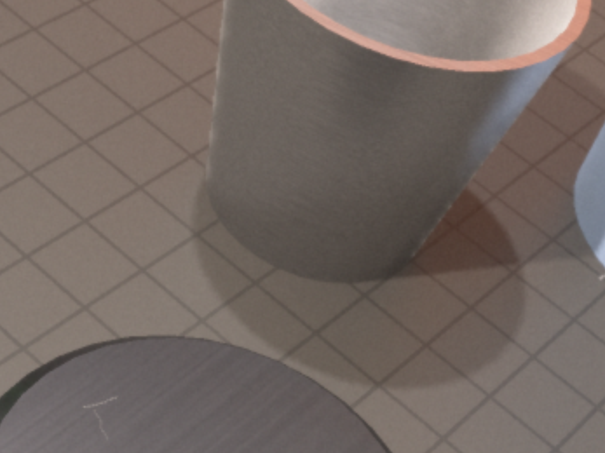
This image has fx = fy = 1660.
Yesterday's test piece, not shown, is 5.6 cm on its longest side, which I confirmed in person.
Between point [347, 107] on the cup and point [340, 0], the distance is 6.8 cm.
